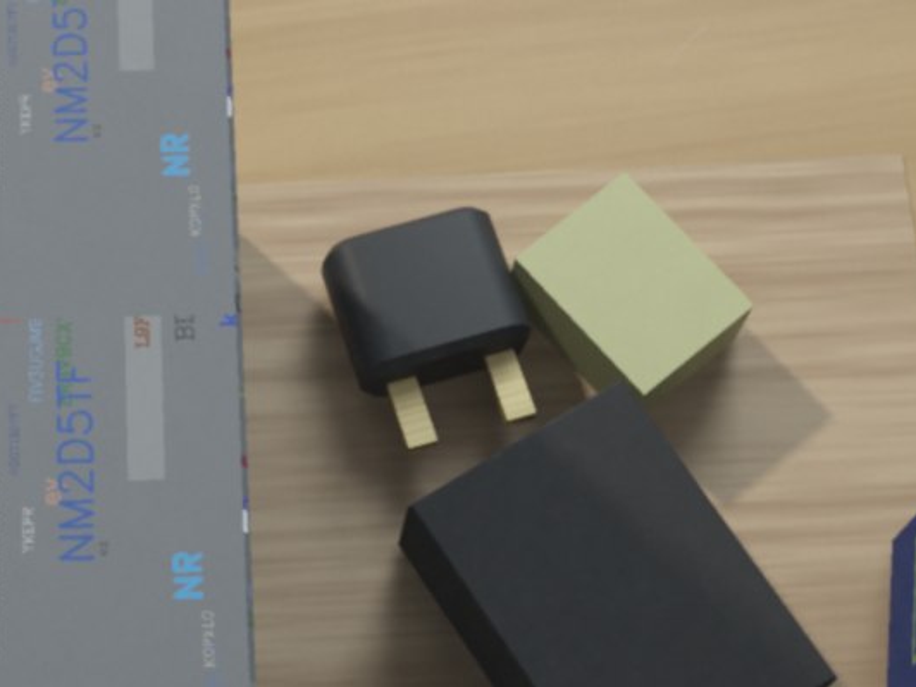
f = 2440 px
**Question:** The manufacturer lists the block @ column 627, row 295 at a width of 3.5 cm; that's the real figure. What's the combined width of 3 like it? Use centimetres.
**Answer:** That comes to 10.5 cm.

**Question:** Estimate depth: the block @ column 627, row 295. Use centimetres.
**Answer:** The camera is 42.6 cm from the block @ column 627, row 295.

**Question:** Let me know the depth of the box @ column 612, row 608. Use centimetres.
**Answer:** Depth: 40 cm.

